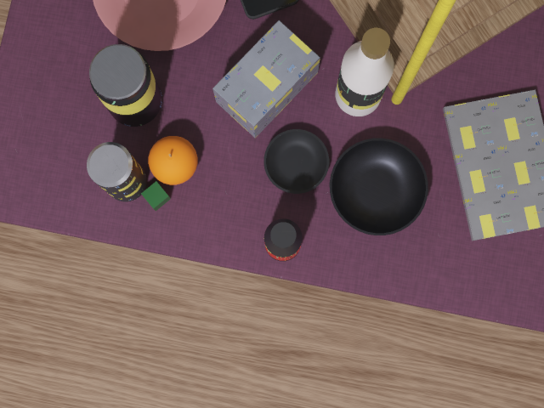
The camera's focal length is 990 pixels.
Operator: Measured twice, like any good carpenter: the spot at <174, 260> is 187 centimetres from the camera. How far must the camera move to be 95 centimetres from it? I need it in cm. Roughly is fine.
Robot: 92
